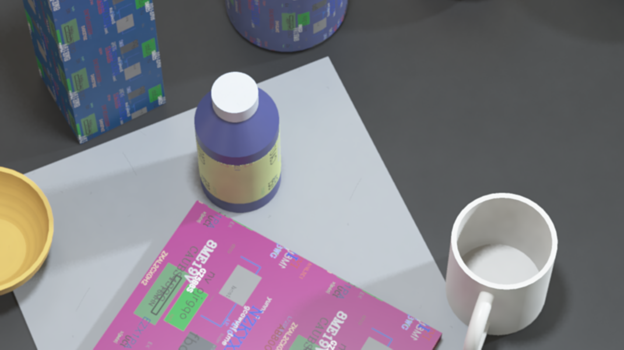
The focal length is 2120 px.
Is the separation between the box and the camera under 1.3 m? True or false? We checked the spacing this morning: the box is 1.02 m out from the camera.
true
